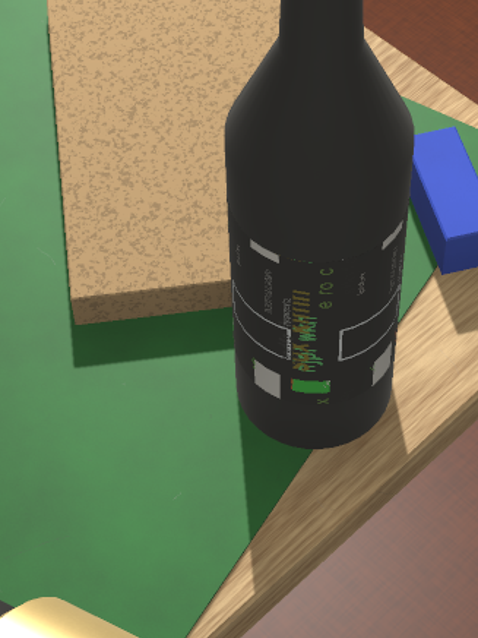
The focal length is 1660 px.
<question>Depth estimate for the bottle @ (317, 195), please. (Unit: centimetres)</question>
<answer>63.8 centimeters</answer>
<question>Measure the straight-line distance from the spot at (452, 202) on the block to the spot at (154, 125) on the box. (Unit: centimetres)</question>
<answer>16.5 centimeters</answer>
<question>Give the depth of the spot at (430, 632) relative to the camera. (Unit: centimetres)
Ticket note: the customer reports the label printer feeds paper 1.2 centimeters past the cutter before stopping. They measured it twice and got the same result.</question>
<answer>167.8 centimeters</answer>
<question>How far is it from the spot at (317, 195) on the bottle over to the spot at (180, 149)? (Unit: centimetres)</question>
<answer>24.4 centimeters</answer>
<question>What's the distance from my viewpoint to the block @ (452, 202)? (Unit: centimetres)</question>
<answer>83.7 centimeters</answer>
